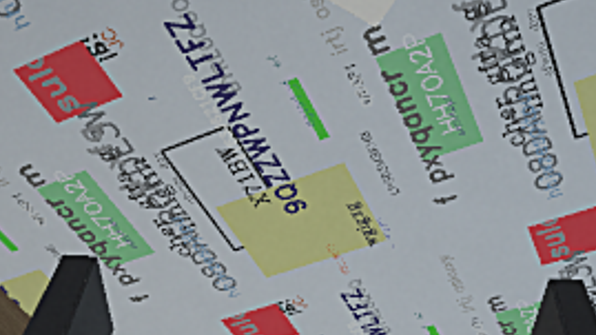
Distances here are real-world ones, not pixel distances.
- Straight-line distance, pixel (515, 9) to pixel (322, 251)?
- 21.2 centimeters
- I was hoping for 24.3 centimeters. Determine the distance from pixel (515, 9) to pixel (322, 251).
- 21.2 centimeters
